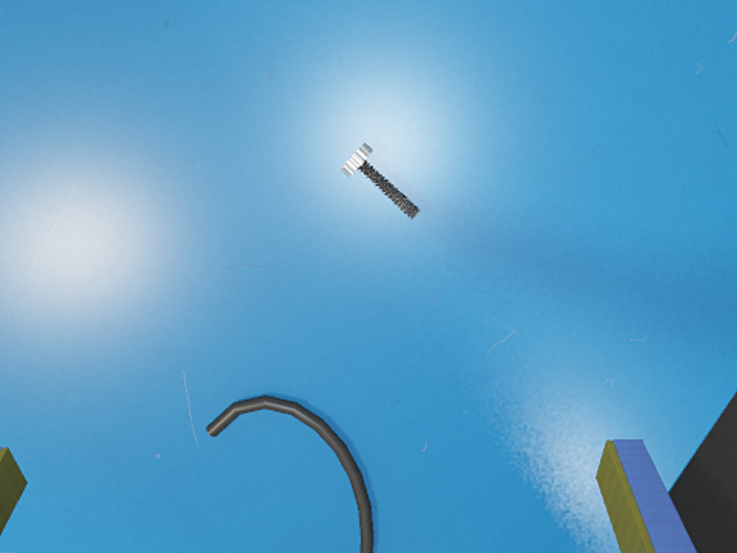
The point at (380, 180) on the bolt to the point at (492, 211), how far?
4.9 centimeters
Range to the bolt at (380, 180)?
25.4 centimeters
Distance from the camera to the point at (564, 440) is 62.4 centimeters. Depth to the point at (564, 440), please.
62.4 centimeters
